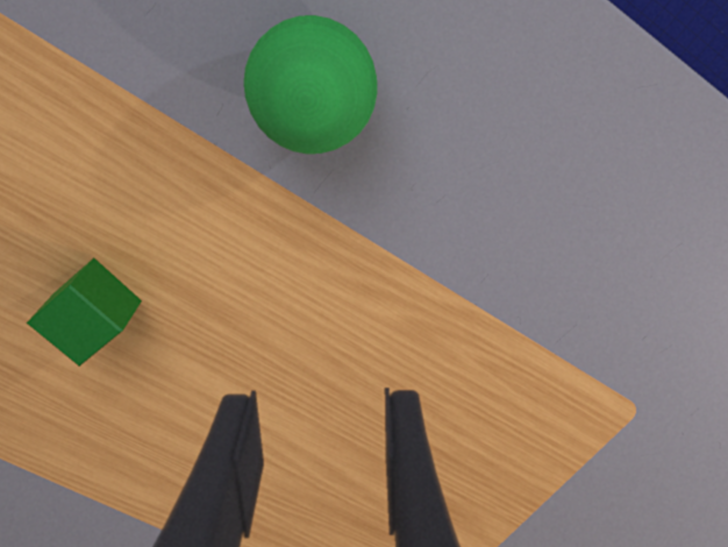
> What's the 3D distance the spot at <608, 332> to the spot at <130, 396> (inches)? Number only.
11
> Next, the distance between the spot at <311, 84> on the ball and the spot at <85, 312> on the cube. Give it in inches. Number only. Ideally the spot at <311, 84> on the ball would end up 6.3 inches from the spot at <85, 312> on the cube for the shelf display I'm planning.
6.4
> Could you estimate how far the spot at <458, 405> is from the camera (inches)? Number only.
15.2
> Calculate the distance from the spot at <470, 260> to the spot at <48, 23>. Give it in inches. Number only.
9.1
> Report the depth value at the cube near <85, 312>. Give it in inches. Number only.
12.5
